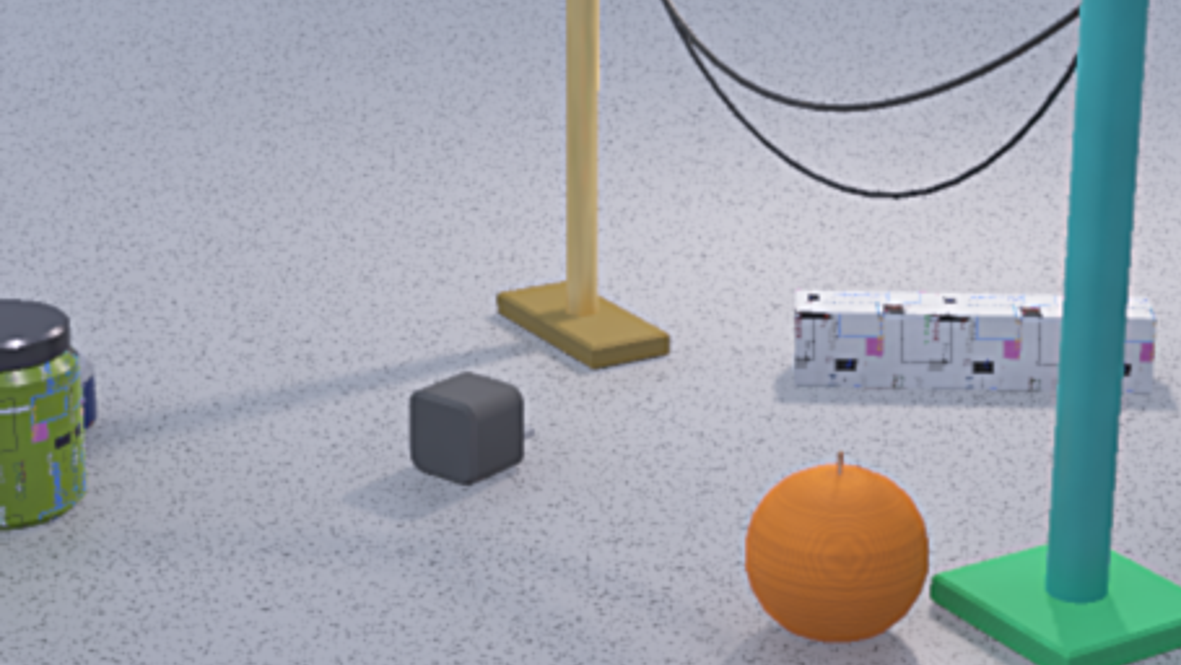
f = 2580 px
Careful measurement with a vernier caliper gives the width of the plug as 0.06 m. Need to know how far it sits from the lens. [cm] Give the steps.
Real size = 6.0 cm (your figure)
Edge pixels: (410, 450), (524, 407)
Apparent size = sqrt((524 - 410)^2 + (450 - 407)^2) = 122 px
Depth = focal length * real size / apparent size = 2580 * 6.0 / 122 = 126.9 cm
